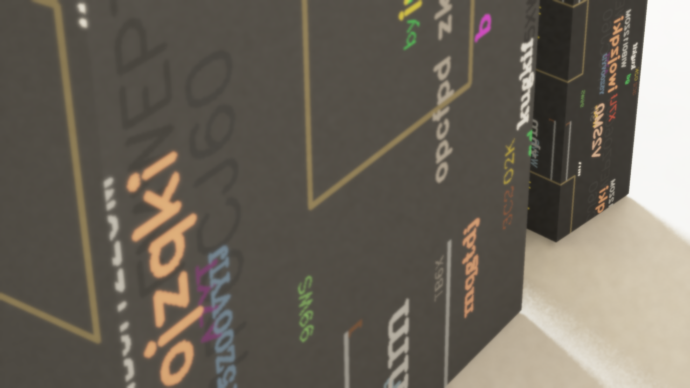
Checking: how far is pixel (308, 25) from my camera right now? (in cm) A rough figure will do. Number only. 32
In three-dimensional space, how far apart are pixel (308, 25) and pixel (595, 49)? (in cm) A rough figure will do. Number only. 16
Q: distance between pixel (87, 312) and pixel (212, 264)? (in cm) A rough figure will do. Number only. 3
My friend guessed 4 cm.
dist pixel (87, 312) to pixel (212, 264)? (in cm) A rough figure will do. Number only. 3
